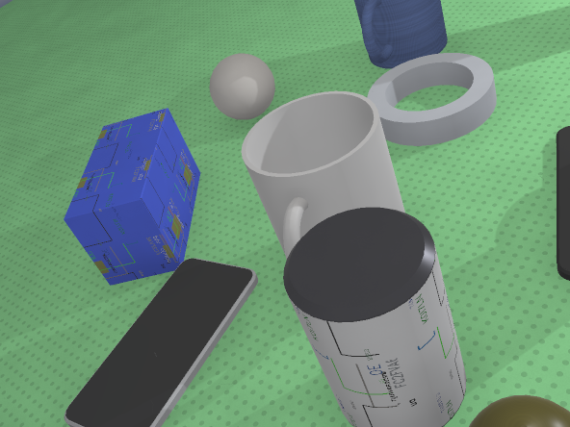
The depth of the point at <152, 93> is 786 millimetres.
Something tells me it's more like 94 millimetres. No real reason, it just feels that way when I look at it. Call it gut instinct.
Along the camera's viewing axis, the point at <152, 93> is 786 millimetres out.
